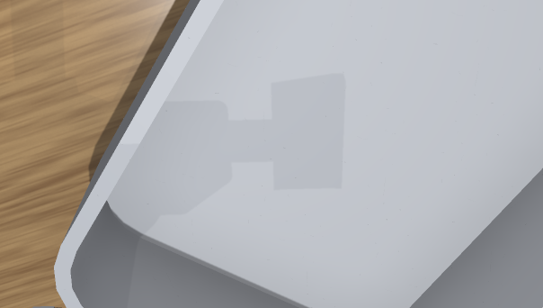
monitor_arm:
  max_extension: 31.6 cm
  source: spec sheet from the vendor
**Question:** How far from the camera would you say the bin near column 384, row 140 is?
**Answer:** 27.3 cm

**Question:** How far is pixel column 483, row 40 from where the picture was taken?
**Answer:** 25 cm

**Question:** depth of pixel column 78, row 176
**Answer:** 28.3 cm

